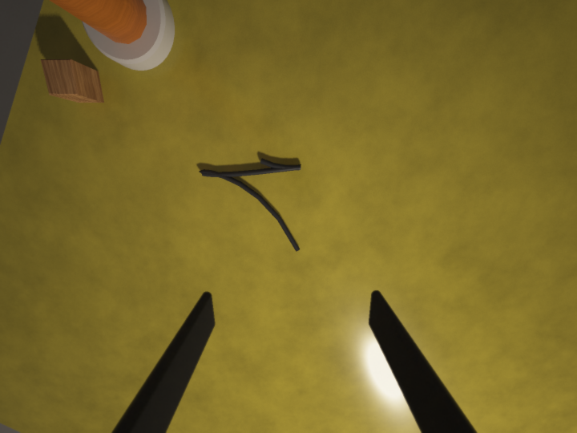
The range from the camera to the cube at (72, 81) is 22.2 cm.
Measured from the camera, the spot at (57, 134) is 26.9 cm away.
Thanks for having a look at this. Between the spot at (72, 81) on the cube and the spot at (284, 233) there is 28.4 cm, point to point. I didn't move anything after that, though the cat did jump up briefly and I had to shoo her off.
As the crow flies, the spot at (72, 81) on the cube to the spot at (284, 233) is 28.4 cm.
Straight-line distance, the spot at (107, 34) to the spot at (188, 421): 58.4 cm.
